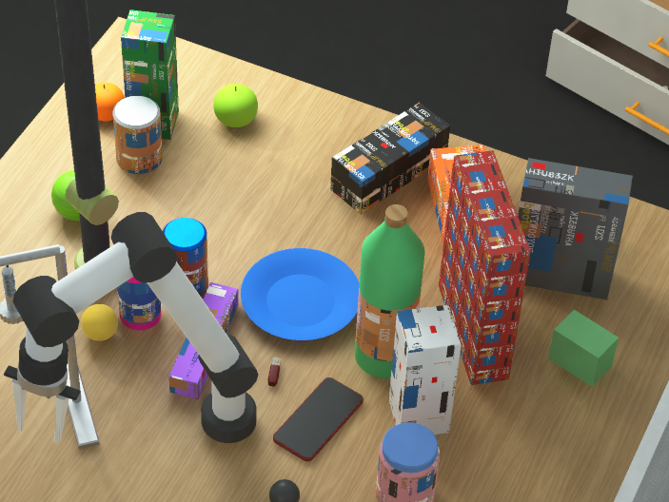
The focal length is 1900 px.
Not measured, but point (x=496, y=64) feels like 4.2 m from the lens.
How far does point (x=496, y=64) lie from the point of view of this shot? 4.18 m
